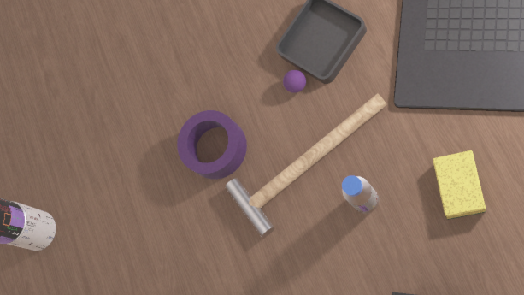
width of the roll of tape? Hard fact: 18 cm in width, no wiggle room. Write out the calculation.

Actual size = 18.0 cm (as stated)
No estimate is needed, so the answer is 18.0 cm.
